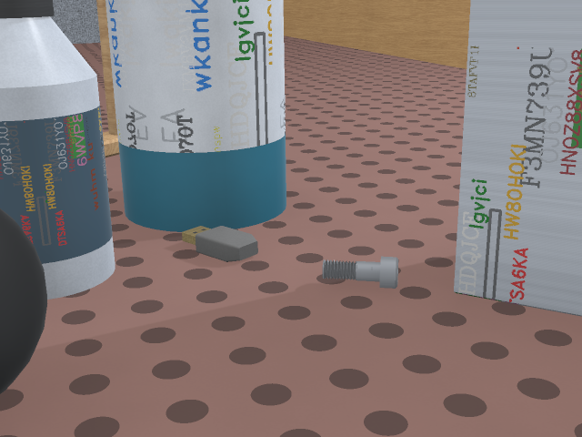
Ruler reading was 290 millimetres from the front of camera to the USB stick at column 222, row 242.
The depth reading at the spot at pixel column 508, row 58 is 227 millimetres.
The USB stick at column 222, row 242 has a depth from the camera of 290 millimetres.
